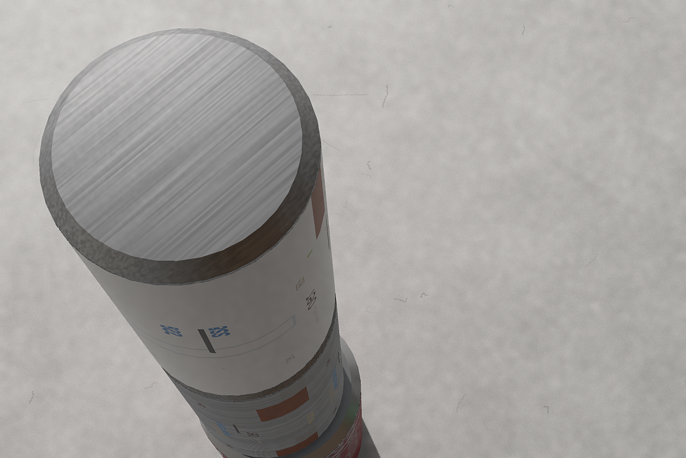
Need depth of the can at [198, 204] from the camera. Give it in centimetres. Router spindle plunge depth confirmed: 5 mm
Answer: 24.2 cm
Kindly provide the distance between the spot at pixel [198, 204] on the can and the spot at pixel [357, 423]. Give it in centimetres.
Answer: 27.4 cm
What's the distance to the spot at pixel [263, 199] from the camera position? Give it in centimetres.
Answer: 24.3 cm
